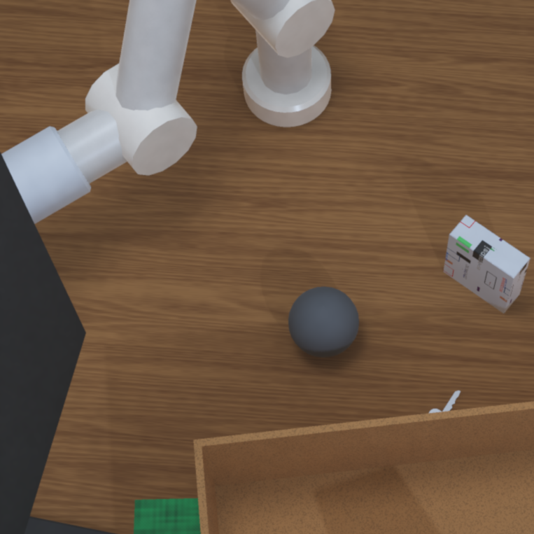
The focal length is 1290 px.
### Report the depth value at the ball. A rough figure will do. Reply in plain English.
In camera coordinates, the ball has a depth of 118cm.

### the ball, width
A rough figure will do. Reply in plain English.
The physical width of the ball comes out to 6cm.

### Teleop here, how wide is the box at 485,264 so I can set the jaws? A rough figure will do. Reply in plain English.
Edge to edge, the box at 485,264 spans 9cm.

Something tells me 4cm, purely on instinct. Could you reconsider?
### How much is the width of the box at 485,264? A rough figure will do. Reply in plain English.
The width across the box at 485,264 works out to 9cm.

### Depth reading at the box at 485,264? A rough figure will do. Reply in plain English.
The box at 485,264 is at a depth of 119cm.

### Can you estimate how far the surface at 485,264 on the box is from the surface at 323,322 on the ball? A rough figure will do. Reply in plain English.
A string stretched from the surface at 323,322 on the ball to the surface at 485,264 on the box would measure 16cm.

